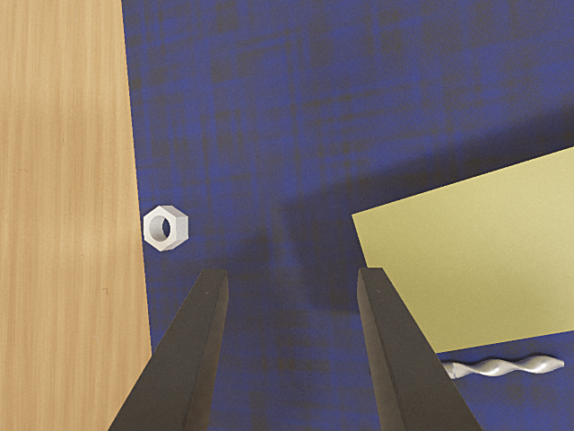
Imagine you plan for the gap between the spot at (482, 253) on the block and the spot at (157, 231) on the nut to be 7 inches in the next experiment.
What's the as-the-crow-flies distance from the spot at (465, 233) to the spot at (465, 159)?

Just about 1.8 inches.

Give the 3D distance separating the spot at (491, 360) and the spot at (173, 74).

Around 6.3 inches, point to point.

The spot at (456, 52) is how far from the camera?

Roughly 5.6 inches from the viewpoint.

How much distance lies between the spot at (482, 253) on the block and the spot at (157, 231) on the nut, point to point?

It comes to 5.1 inches.

